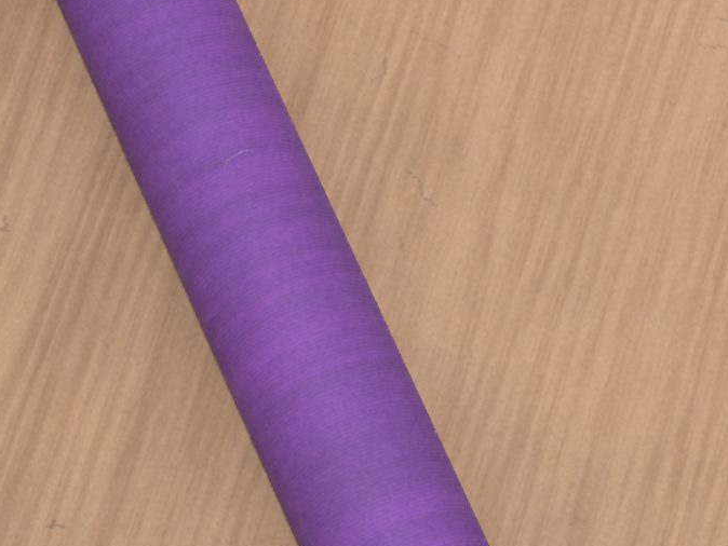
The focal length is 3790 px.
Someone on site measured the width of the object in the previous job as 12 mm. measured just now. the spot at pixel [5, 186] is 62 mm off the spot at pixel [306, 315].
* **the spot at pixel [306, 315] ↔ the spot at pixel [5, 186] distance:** 62 mm
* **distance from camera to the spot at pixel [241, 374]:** 546 mm
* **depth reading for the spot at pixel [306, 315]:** 543 mm
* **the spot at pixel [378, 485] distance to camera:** 533 mm
